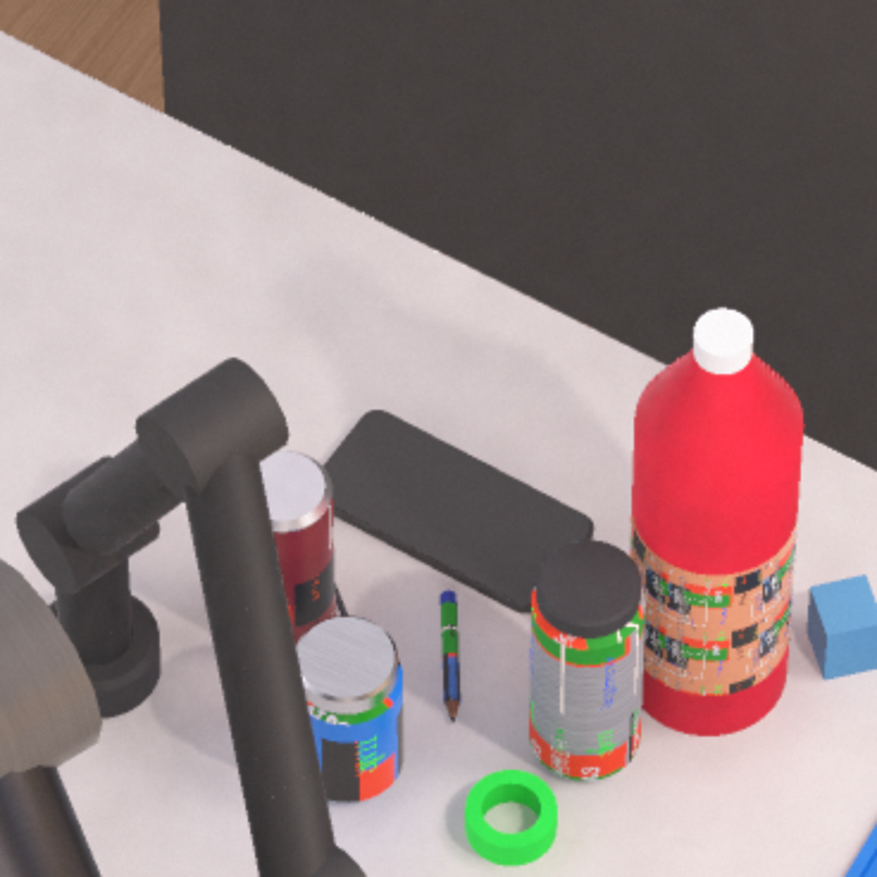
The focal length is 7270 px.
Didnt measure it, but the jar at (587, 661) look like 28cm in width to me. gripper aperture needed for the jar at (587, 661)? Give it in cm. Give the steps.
Distance ≈ 384.8 cm
Opposite edges: (530, 659), (642, 663)
Apparent size = √((642 - 530)² + (663 - 659)²) = 112 px
True size = distance · apparent size / focal length = 384.8 · 112 / 7270 = 5.9 cm
